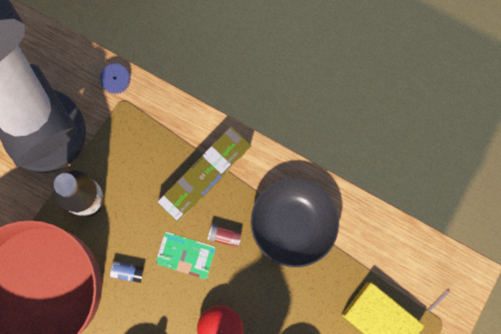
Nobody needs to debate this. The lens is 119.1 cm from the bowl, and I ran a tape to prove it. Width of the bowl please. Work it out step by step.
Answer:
Depth = 119.1 cm (from the question)
Edge pixels: (250, 222), (338, 222)
Size in the image = 338 - 250 = 88 px
Focal length ≈ 750 px
Physical size = depth × size in the image / focal length = 119.1 × 88 / 750 = 14.0 cm
